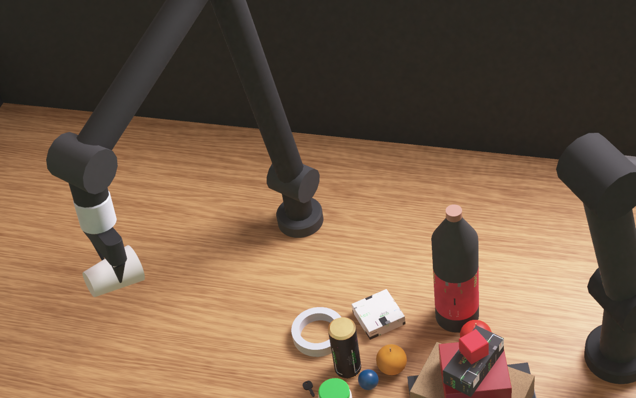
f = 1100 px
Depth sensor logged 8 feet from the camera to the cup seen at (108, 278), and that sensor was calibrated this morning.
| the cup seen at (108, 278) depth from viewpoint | 8 feet |
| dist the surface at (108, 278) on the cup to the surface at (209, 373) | 1.6 feet |
